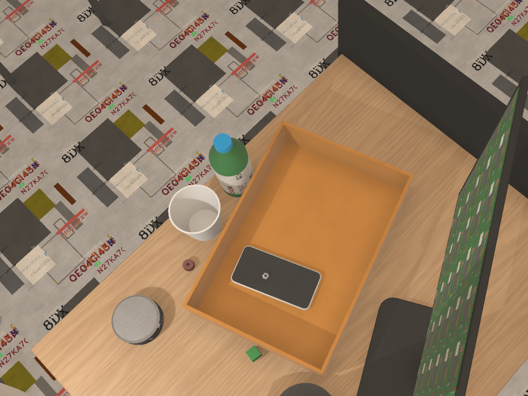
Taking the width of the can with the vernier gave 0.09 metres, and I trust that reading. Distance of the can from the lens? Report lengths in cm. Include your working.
Real span = 9.0 cm (as stated)
Opposite edges: (115, 308), (160, 331)
Span in pixels = √((160 − 115)² + (331 − 308)²) = 51 px
Focal length ≈ 590 px
Distance = focal length × real span / span in pixels = 590 × 9.0 / 51 = 104.1 cm
